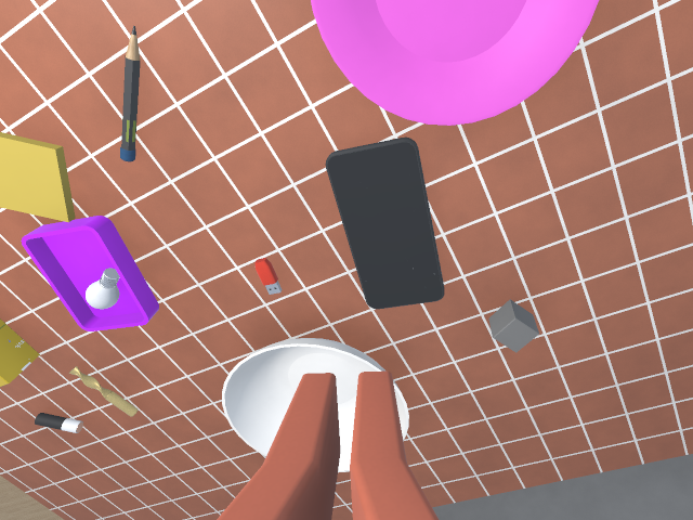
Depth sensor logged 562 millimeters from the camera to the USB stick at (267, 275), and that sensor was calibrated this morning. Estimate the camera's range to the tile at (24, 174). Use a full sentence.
Measured from the camera, the tile at (24, 174) is 540 millimeters away.

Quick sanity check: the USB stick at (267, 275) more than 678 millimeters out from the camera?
nope

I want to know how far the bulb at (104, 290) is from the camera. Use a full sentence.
The distance from the camera to the bulb at (104, 290) is 587 millimeters.

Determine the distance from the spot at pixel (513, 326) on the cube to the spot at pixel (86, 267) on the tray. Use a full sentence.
From the spot at pixel (513, 326) on the cube to the spot at pixel (86, 267) on the tray it is 554 millimeters.

